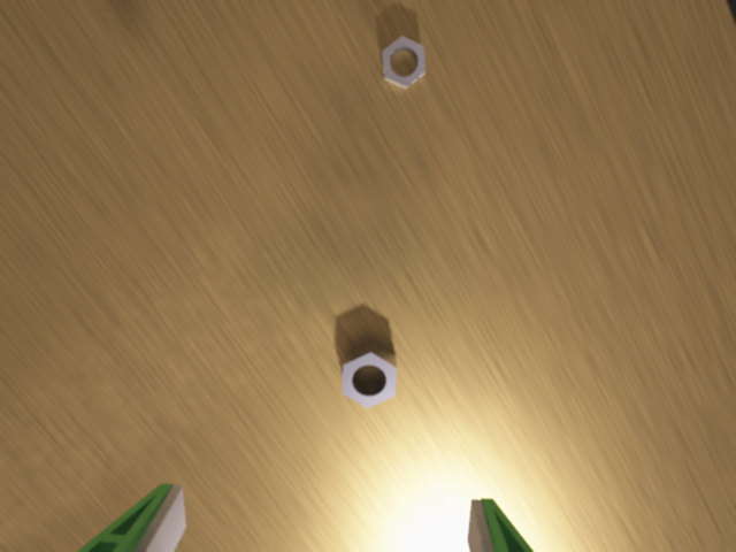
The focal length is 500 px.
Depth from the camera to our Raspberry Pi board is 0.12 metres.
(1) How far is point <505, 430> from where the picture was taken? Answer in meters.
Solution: 0.2
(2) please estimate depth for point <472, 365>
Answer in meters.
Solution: 0.19
